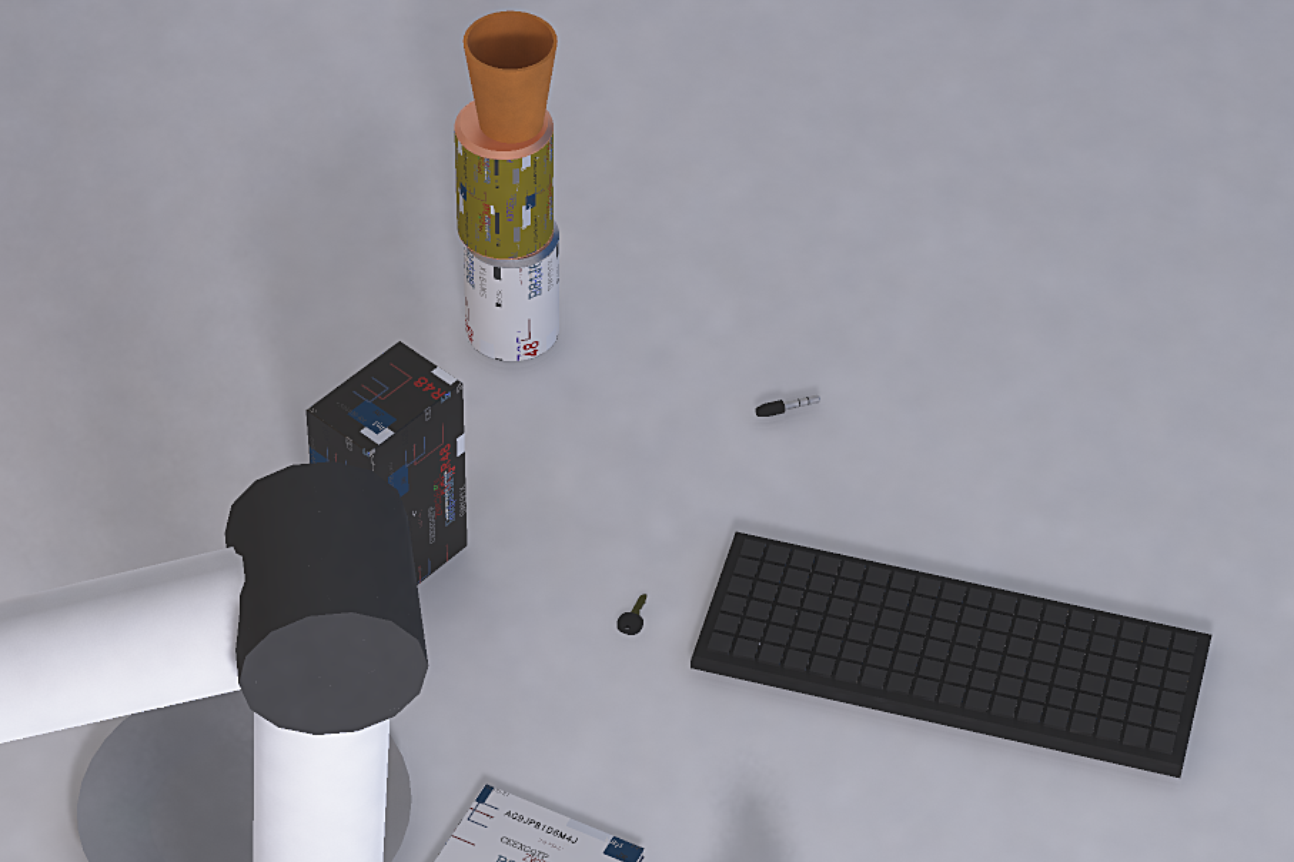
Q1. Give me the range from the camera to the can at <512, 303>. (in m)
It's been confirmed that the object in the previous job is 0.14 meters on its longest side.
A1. 2.67

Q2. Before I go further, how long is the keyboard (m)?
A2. 0.36

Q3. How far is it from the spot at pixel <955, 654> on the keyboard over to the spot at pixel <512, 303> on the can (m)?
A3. 0.45

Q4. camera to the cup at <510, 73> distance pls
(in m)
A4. 2.51

